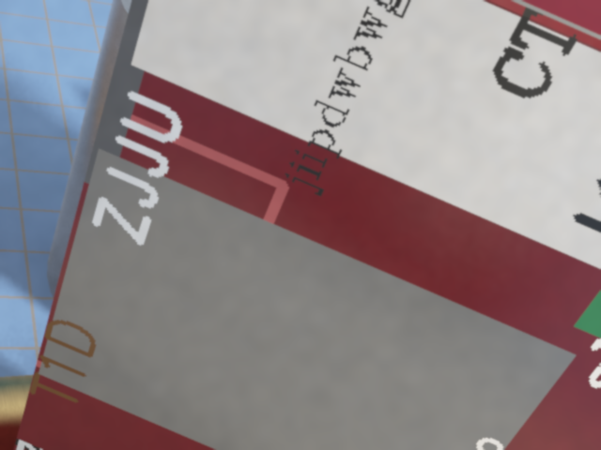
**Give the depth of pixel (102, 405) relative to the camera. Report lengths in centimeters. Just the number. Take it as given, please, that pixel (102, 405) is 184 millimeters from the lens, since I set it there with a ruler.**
18.4

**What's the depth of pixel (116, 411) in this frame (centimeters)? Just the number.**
18.4

